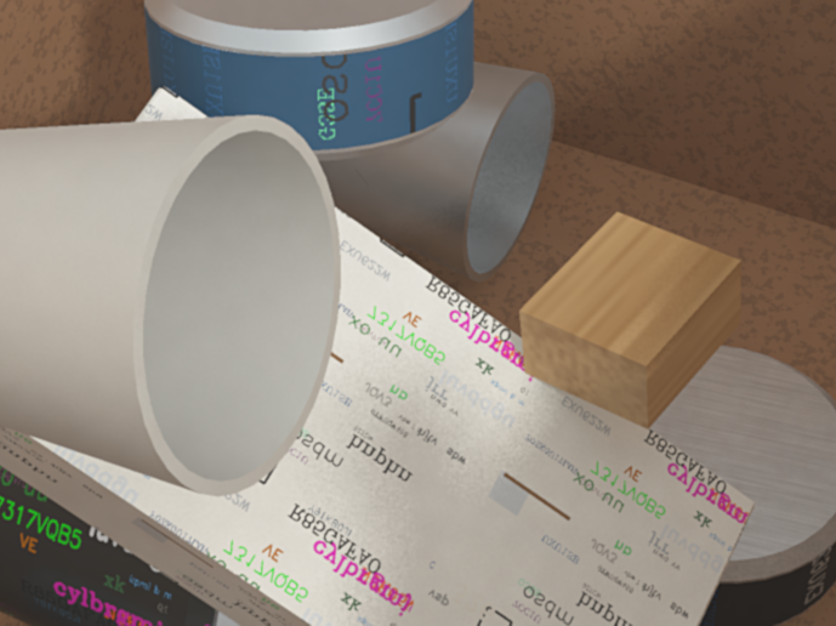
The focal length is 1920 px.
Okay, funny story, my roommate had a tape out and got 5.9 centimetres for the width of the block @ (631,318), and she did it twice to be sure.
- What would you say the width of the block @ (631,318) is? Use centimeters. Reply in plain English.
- 5.9 centimetres, as you mentioned.
